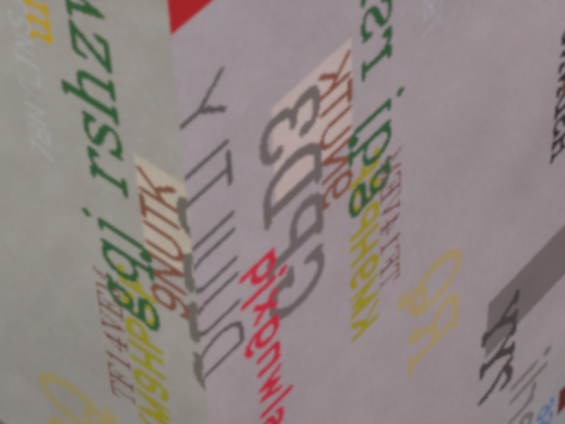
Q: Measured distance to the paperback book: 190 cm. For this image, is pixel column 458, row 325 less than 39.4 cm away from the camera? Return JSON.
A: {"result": true}
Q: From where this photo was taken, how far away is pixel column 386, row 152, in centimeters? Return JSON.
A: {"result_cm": 25.8}
